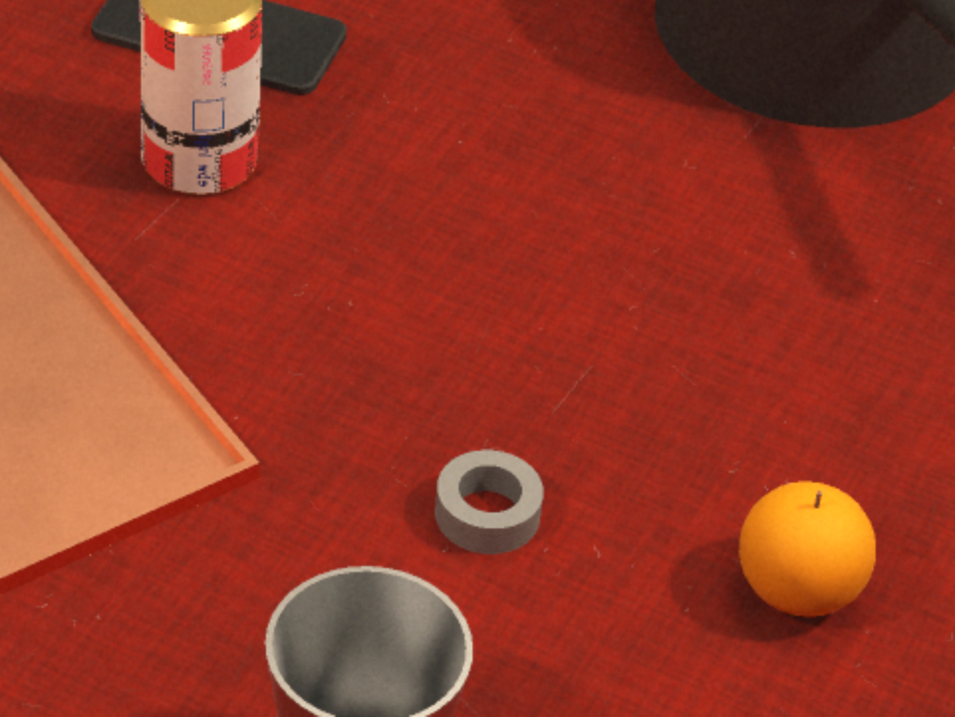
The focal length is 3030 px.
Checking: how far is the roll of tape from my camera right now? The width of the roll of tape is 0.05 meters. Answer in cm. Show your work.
True size ≈ 5.0 cm (given)
Opposite edges: (435, 502), (541, 502)
Apparent size = 541 − 435 = 106 px
Distance from the camera = focal length × true size ÷ apparent size = 3030 × 5.0 ÷ 106 = 142.9 cm
